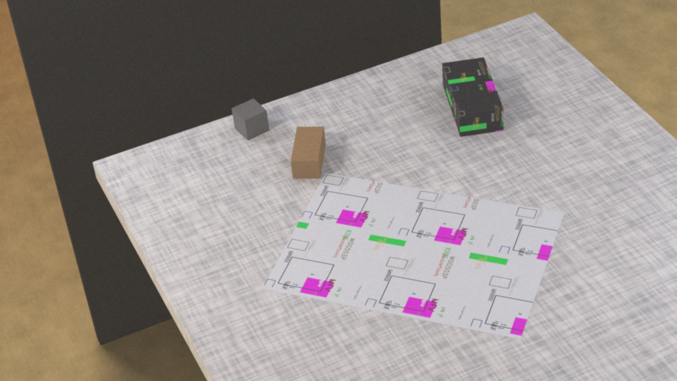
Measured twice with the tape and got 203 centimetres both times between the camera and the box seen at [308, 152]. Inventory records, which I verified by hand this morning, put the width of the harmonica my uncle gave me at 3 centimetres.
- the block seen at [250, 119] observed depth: 210 centimetres
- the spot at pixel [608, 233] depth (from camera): 190 centimetres
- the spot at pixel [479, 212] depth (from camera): 195 centimetres
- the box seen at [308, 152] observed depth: 203 centimetres
